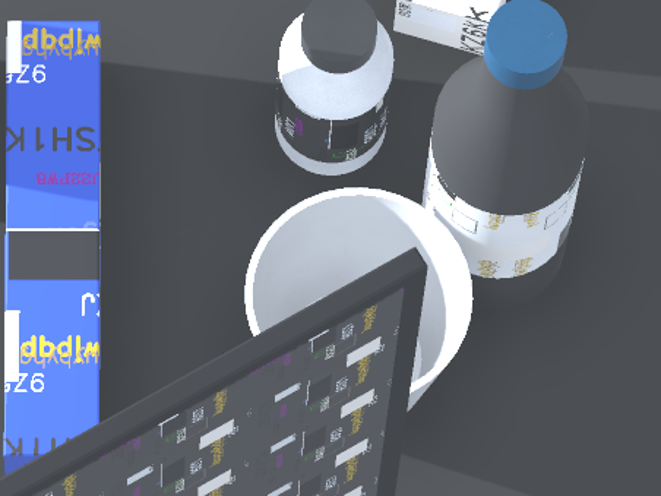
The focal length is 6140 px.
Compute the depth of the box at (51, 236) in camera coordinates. 2.44 metres
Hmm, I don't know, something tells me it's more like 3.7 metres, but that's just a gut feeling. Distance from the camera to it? 2.44 metres
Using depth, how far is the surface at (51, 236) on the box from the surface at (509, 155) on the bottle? 0.21 metres
